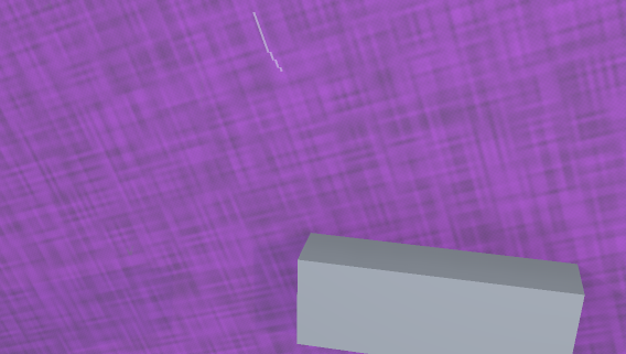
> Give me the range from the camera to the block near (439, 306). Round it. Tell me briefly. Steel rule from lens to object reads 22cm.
22cm.
